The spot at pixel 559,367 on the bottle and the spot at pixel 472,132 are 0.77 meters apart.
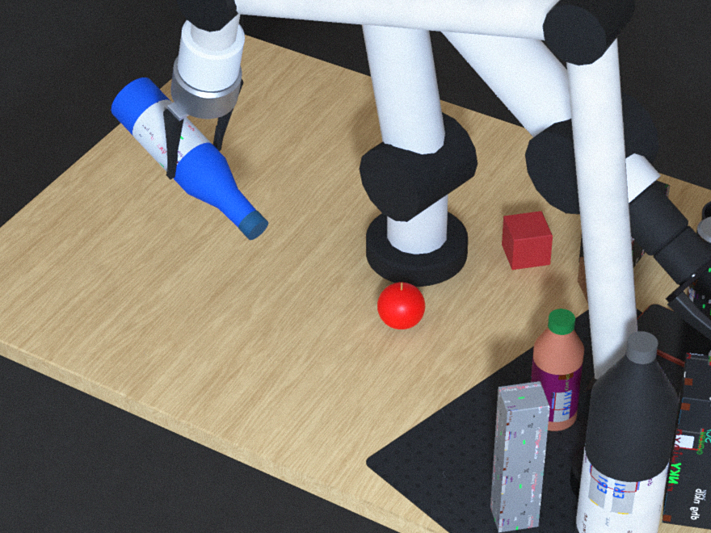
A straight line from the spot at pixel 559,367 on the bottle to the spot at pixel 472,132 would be 0.77 meters long.
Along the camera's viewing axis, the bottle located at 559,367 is 2.57 meters out.
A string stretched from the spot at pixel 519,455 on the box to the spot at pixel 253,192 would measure 0.89 meters.
